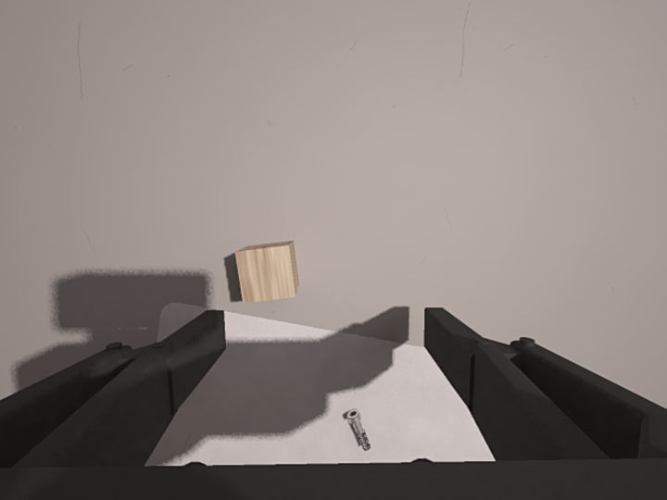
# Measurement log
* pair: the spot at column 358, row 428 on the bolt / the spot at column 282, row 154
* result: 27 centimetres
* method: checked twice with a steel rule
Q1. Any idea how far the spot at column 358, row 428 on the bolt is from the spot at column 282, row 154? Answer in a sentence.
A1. Going straight from the spot at column 358, row 428 on the bolt to the spot at column 282, row 154 covers 27 centimetres.

